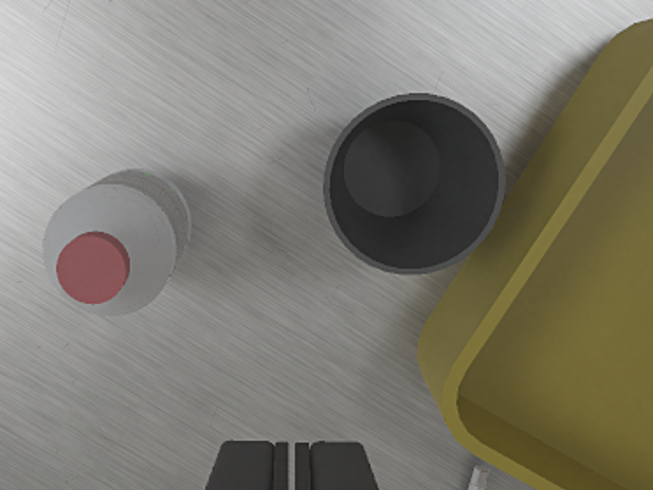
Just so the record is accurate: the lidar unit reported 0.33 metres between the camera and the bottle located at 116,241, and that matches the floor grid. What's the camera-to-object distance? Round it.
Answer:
0.33 metres
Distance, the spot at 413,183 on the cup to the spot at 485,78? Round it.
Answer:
0.06 metres
